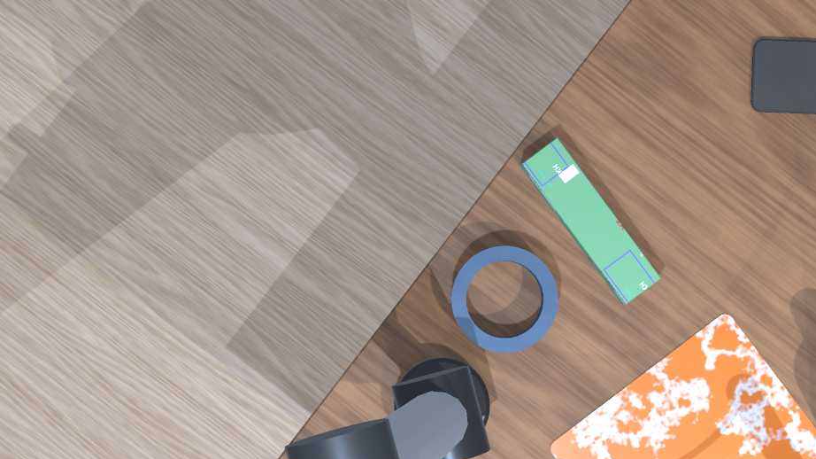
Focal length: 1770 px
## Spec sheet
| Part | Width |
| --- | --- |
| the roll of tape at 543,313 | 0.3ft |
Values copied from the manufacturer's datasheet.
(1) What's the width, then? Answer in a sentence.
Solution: The width across the roll of tape at 543,313 works out to 0.3ft.
